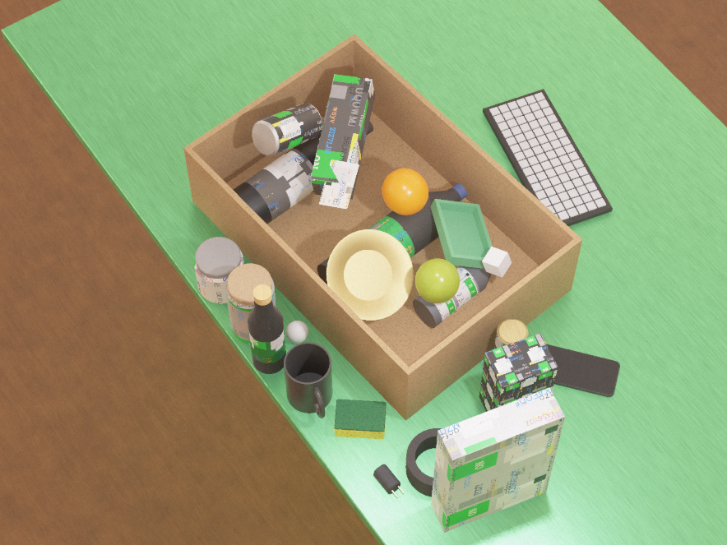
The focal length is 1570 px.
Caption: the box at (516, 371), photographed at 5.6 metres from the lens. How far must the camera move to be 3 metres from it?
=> 2.6 metres.
